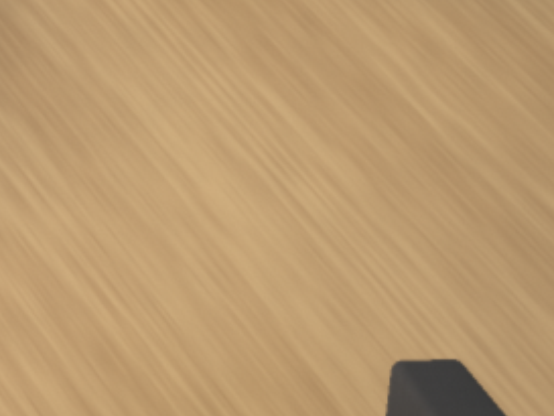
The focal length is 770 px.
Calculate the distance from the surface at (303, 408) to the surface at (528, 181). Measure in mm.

73 mm

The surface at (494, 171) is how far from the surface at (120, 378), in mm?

99 mm

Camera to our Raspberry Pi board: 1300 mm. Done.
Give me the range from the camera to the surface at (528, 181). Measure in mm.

189 mm

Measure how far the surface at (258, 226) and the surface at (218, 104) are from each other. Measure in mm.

32 mm

